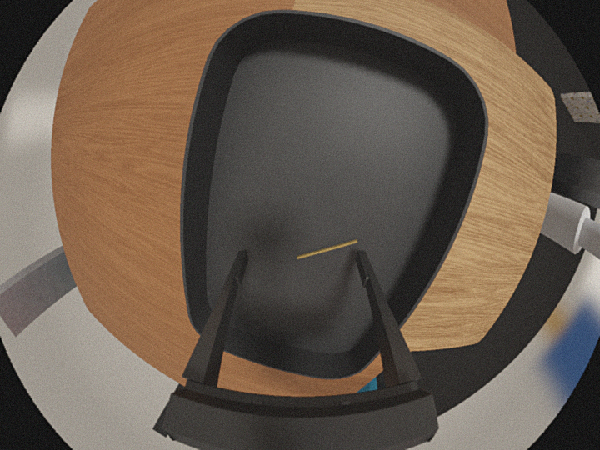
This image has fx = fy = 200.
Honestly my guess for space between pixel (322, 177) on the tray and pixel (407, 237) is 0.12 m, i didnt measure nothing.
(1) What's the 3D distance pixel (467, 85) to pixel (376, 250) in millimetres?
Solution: Approximately 152 mm
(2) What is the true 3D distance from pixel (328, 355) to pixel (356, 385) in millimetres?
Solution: Approximately 122 mm
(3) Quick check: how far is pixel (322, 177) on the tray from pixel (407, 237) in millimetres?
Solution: Approximately 88 mm
